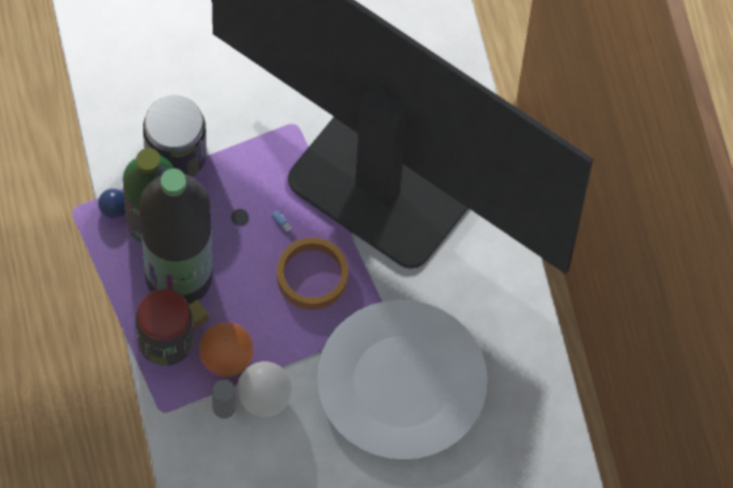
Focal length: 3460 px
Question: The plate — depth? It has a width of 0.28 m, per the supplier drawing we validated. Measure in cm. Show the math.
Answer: Real span = 28.0 cm, as given
Endpoints: (317, 379), (486, 379)
Span in the image = 486 - 317 = 169 px
Distance from the camera = focal length * real span / span in the image = 3460 * 28.0 / 169 = 573.3 cm
